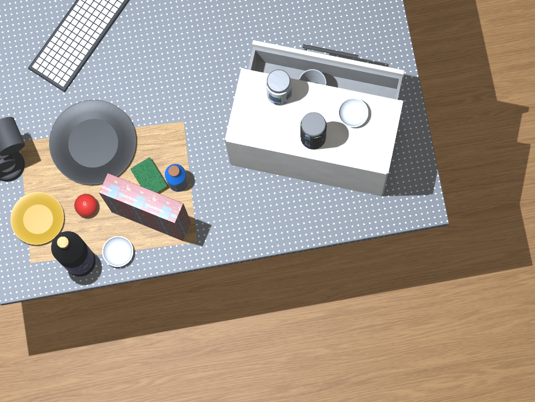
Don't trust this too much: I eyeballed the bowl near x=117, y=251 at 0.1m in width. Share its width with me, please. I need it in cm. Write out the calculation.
Depth ≈ 420.5 cm
Edge pixels: (102, 251), (132, 251)
Apparent span = 132 - 102 = 30 px
Focal length ≈ 1480 px
Physical span = depth × apparent span / focal length = 420.5 × 30 / 1480 = 8.5 cm
